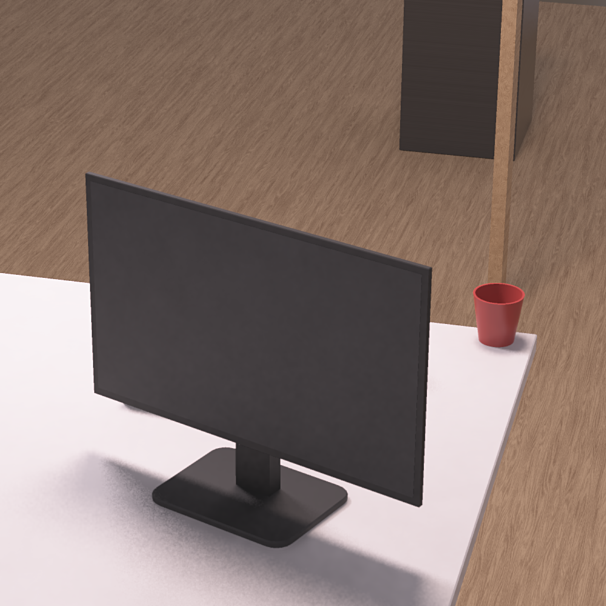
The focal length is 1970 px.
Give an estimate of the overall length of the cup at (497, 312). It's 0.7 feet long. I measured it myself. Based on your figure, 0.7 feet.
